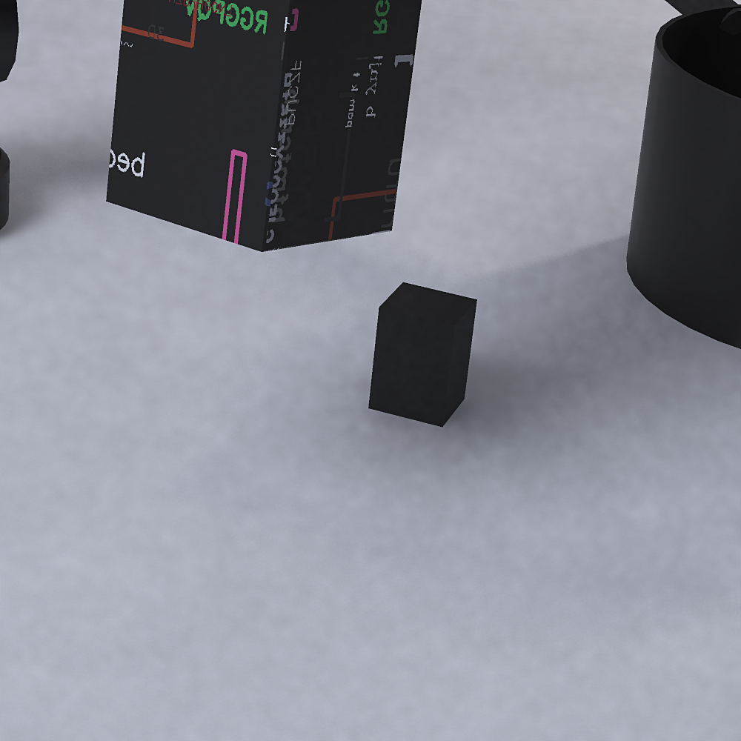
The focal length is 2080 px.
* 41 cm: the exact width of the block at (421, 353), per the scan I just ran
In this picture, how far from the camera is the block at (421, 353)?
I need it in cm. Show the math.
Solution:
41 cm can't be right, so I'll go by the picture.
Real size ≈ 4.1 cm
Endpoints: (375, 348), (468, 360)
Size in the image = sqrt((468 - 375)^2 + (360 - 348)^2) = 94 px
Depth = focal length * real size / size in the image = 2080 * 4.1 / 94 = 90.7 cm
